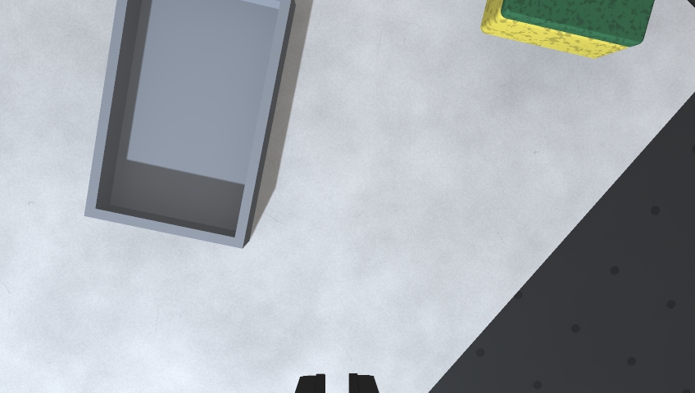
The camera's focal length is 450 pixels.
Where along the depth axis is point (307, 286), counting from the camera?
0.21 m.
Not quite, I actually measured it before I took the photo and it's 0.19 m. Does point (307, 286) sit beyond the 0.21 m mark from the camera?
No.
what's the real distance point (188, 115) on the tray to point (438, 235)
0.11 m.
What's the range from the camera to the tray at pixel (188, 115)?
0.18 m.
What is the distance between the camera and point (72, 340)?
0.19 m.
